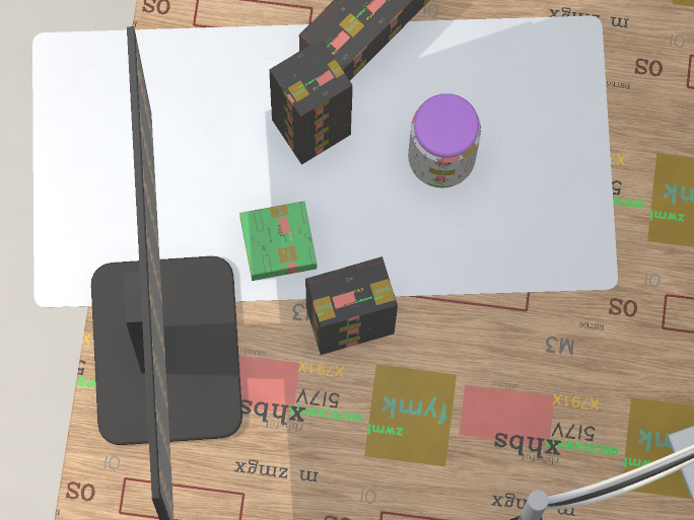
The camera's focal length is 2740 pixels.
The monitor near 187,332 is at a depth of 10.6 ft.
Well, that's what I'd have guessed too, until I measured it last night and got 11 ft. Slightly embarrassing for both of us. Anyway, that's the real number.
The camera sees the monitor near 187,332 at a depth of 11 ft.
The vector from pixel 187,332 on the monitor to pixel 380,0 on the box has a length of 1.6 ft.
